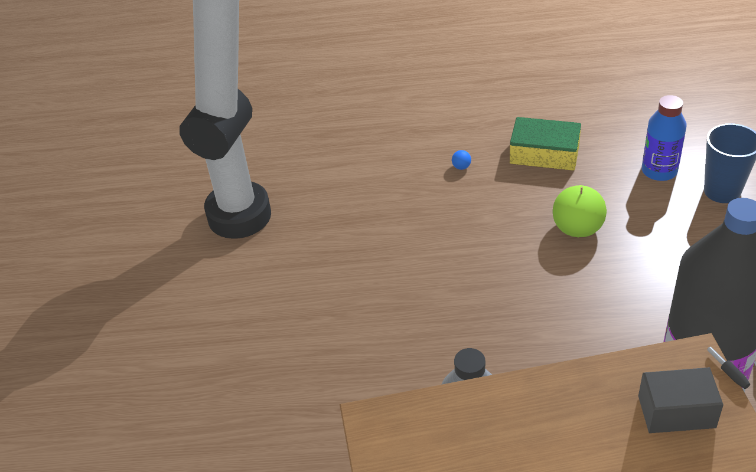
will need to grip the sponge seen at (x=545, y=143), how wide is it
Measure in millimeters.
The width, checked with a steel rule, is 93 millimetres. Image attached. 93 millimetres
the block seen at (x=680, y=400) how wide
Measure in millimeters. around 54 millimetres
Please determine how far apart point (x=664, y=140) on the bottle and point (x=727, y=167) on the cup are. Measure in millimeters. around 89 millimetres
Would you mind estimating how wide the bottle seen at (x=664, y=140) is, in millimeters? around 48 millimetres
